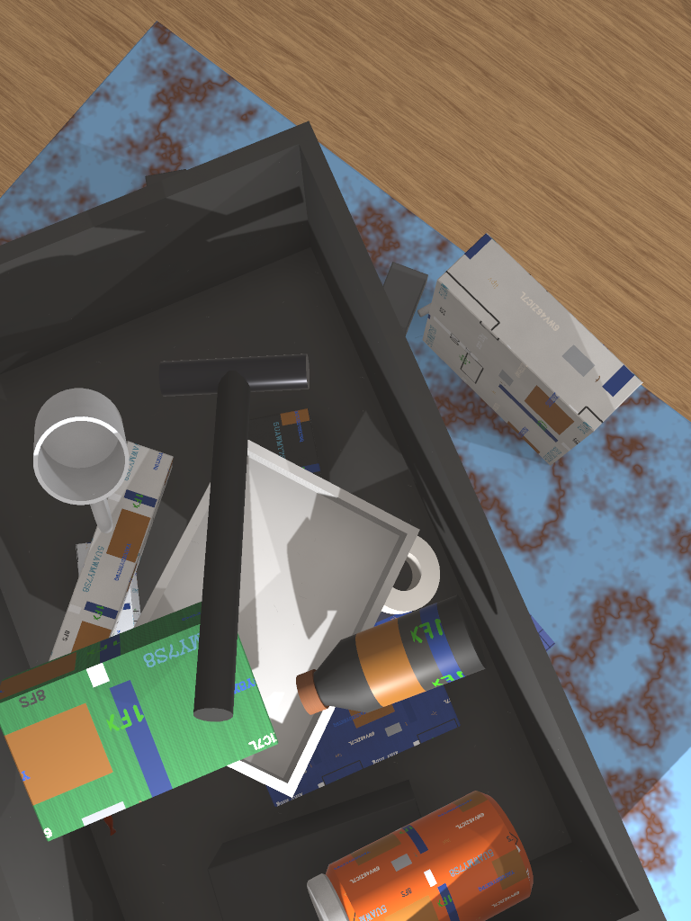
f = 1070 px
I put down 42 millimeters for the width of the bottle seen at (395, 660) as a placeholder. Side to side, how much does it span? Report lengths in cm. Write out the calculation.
Depth ≈ 75.7 cm
Endpoints: (373, 627), (401, 699)
Size in pixels = √((401 - 373)² + (699 - 627)²) = 77 px
Physical size = depth × size in pixels / focal length = 75.7 × 77 / 1070 = 5.4 cm
